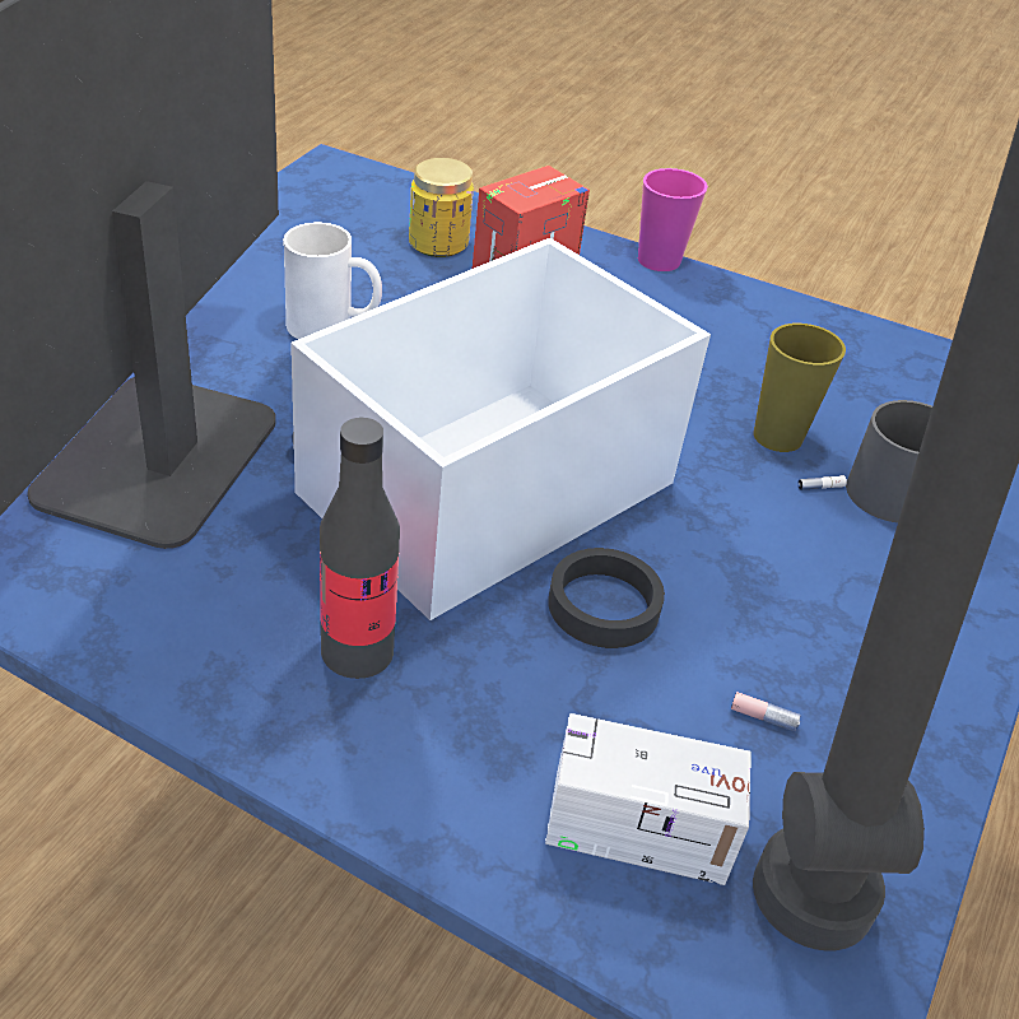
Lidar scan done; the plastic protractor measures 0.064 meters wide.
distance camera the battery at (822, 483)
It's 1.143 meters away.

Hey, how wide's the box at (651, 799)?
Maybe 0.127 meters.

